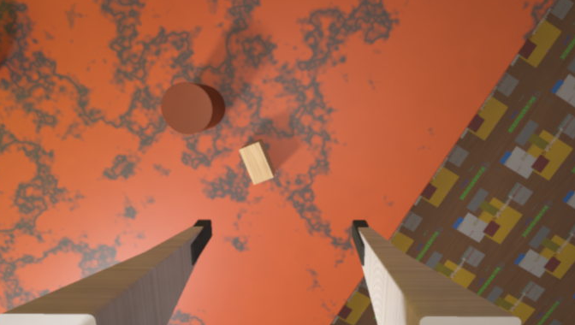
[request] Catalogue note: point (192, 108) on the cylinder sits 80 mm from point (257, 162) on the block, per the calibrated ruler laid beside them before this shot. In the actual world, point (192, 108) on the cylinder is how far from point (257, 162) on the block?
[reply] 80 mm
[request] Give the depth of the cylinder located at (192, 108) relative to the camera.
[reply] 259 mm
